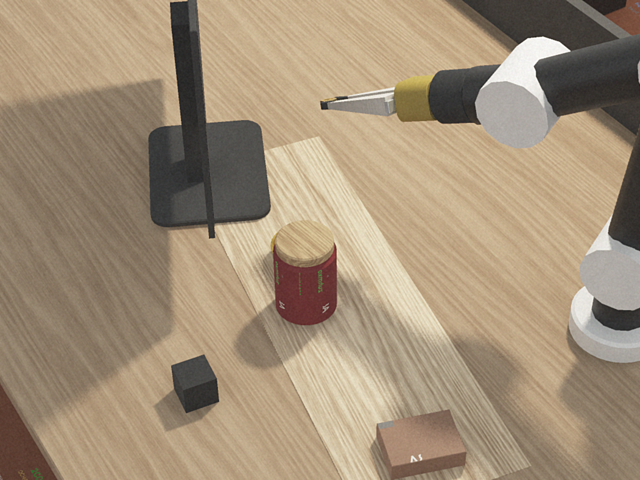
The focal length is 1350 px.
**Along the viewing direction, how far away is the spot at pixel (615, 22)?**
The distance from the camera to the spot at pixel (615, 22) is 10.9 feet.

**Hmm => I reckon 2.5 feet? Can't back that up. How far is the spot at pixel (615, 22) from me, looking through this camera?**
The depth of the spot at pixel (615, 22) is 10.9 feet.

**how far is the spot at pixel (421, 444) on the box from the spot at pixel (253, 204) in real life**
Straight-line distance, the spot at pixel (421, 444) on the box to the spot at pixel (253, 204): 1.6 feet.

